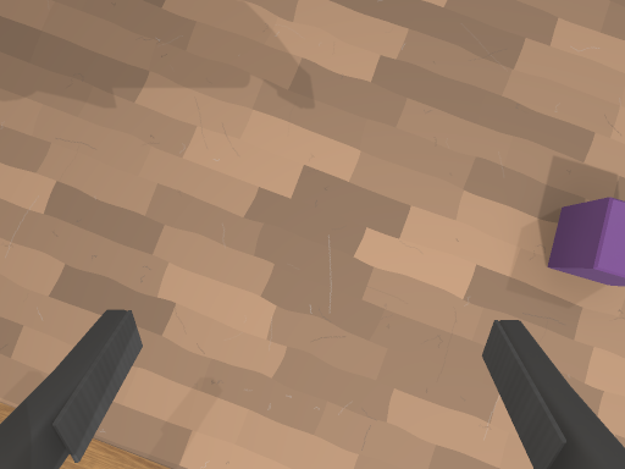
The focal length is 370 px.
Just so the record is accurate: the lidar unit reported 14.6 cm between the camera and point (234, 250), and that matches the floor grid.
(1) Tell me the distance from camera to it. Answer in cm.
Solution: 14.6
